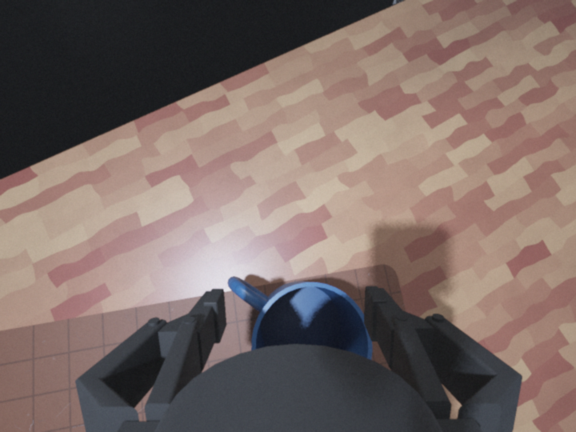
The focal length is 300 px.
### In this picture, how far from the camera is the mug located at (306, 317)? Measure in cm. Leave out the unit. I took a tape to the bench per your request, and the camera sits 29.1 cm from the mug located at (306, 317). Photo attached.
29.1

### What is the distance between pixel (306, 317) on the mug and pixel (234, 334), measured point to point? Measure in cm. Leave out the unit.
7.1

